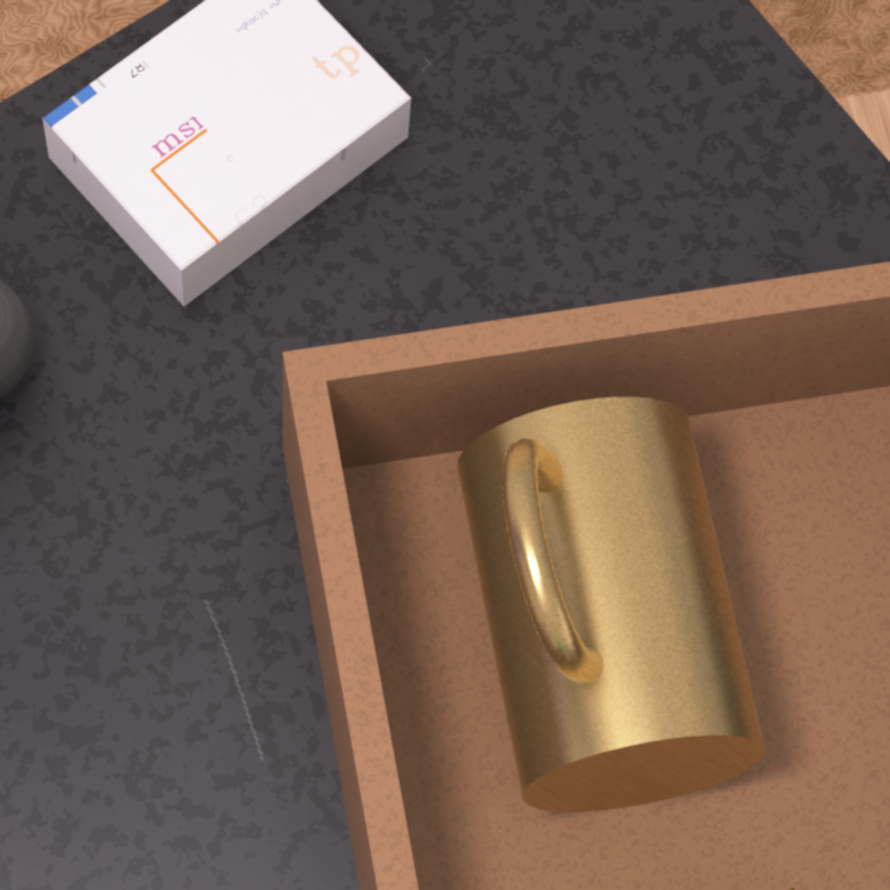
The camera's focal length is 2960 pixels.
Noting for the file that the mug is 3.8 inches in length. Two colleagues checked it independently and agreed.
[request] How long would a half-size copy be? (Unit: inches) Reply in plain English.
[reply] That comes to 1.9 inches.
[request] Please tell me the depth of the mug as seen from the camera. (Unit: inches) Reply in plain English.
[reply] 26 inches from the camera.
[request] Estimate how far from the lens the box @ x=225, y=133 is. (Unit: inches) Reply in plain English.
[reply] The depth is 29.3 inches.
